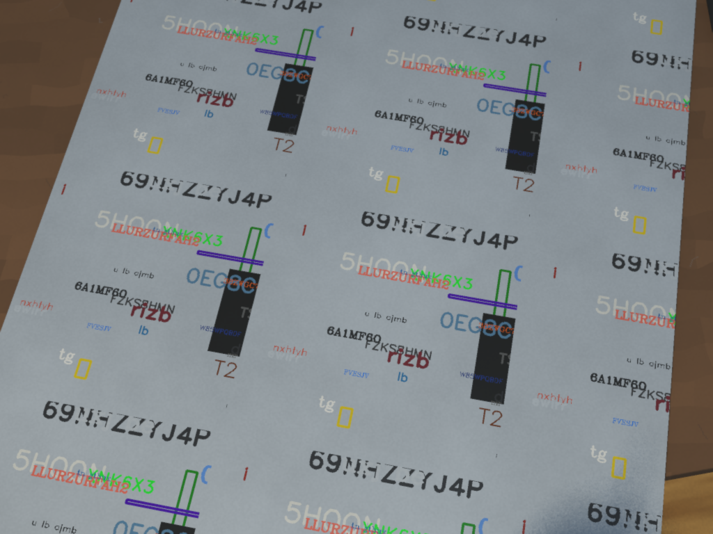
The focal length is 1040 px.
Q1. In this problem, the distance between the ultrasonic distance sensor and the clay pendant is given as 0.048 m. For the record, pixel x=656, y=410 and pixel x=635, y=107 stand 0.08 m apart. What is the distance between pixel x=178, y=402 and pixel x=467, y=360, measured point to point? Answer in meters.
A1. 0.065

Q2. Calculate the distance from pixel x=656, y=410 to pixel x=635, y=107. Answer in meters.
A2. 0.08

